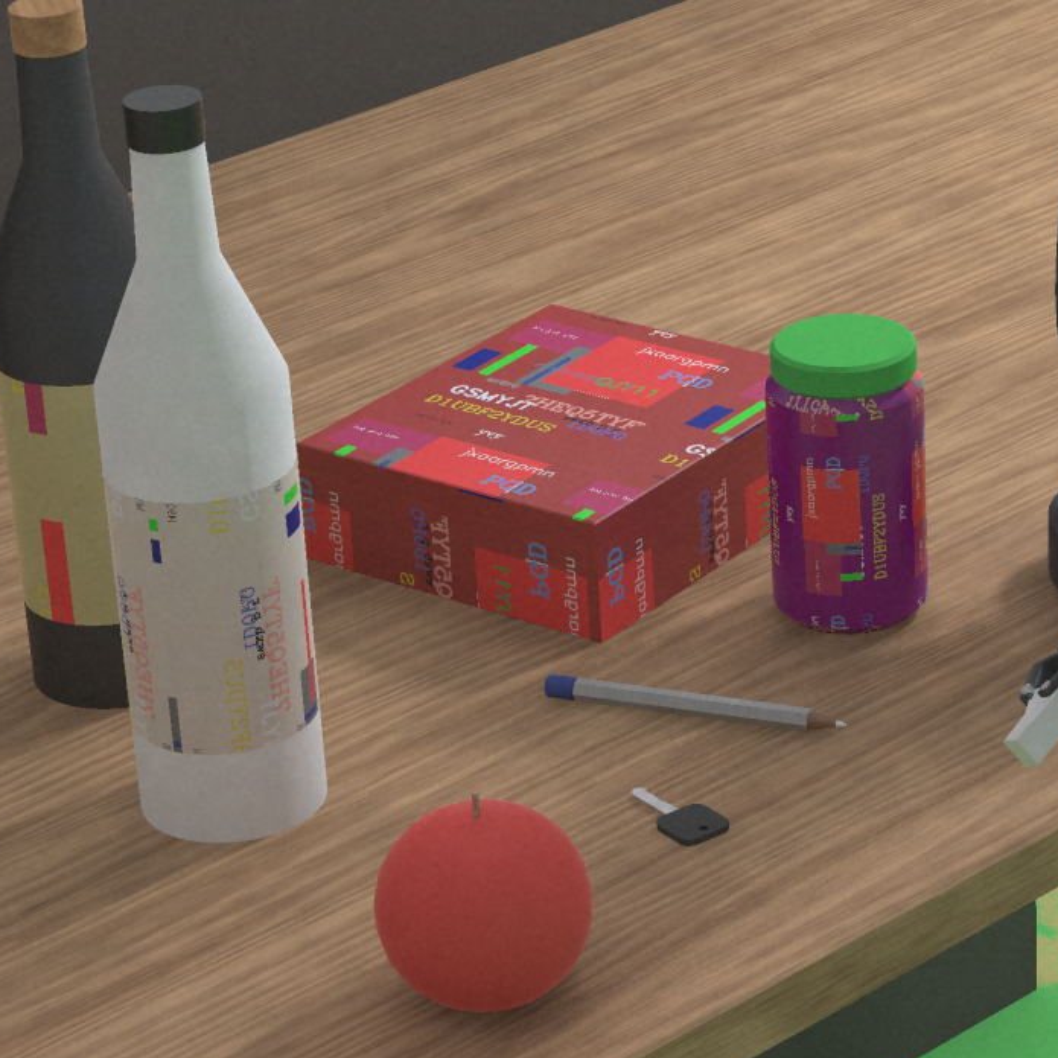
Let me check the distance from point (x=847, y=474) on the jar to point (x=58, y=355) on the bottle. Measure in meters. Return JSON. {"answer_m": 0.33}
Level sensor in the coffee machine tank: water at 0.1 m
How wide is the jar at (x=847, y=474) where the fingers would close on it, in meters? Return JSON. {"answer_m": 0.07}
